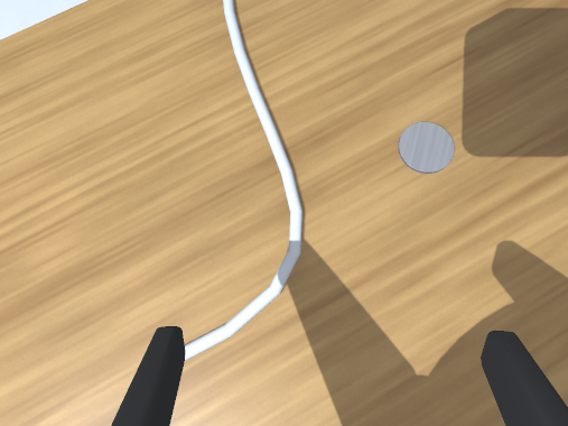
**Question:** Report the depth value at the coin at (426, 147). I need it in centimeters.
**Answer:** 18.8 cm.

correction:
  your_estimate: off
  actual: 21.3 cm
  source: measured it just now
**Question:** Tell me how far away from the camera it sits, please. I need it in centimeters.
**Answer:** 21.3 cm.

